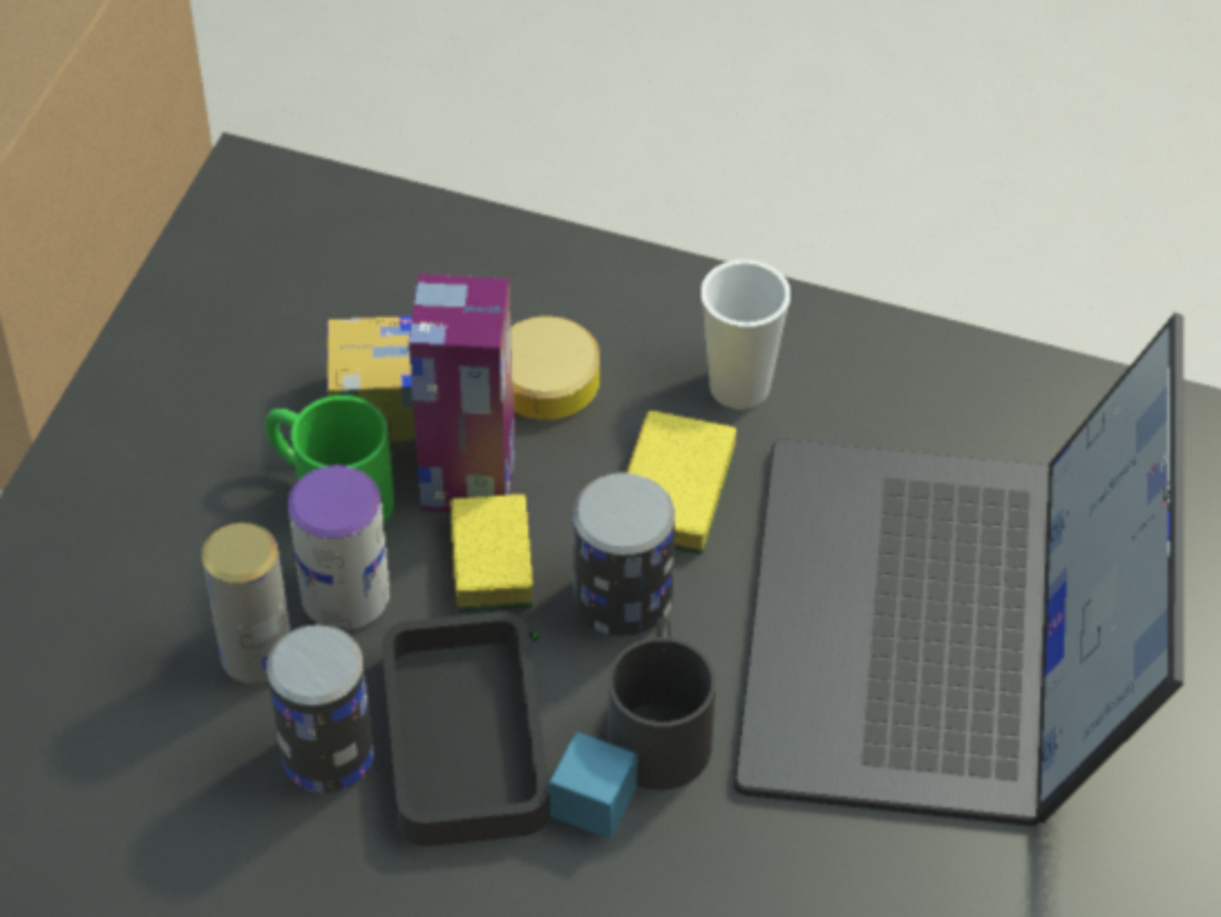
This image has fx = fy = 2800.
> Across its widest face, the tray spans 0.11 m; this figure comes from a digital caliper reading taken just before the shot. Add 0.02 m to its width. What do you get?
0.13 m
